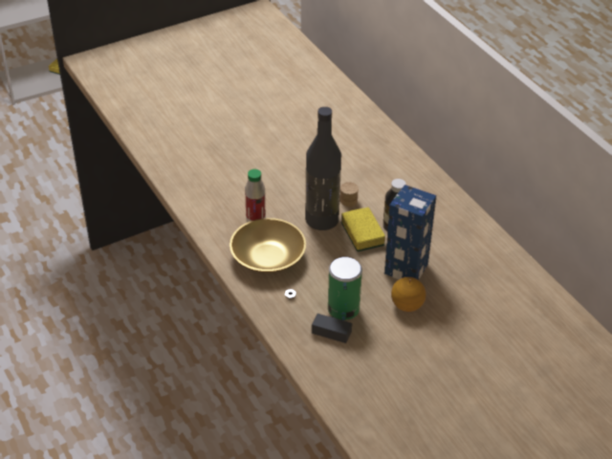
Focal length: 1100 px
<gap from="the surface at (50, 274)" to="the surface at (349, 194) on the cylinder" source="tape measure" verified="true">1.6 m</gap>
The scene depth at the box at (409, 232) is 2.9 m.
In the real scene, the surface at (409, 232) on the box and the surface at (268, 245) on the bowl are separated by 0.4 m, point to point.
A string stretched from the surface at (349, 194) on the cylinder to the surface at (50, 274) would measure 1.6 m.
